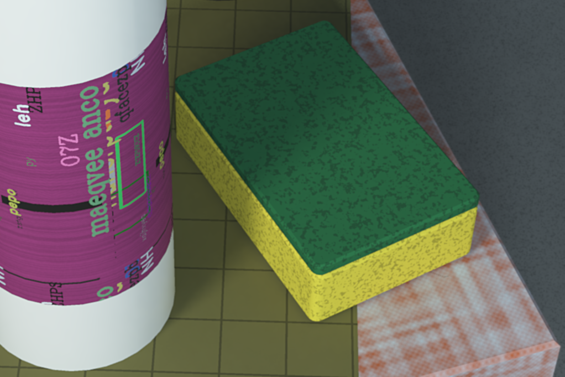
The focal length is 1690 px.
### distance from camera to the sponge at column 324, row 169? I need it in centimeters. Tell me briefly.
The camera sees the sponge at column 324, row 169 at a depth of 65.3 centimeters.

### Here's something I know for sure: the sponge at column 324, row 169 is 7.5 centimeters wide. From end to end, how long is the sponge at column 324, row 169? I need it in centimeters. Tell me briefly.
Along its longest axis, the sponge at column 324, row 169 measures 11.1 centimeters.

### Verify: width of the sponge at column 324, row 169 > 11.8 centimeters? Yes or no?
no

